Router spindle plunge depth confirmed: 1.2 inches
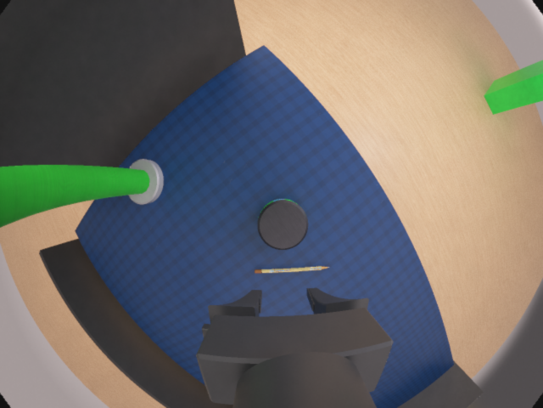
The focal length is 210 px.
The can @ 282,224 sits 13 inches from the camera.
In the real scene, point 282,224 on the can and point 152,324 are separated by 17 inches, point to point.
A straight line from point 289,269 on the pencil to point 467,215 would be 68 inches long.
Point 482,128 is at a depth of 42 inches.
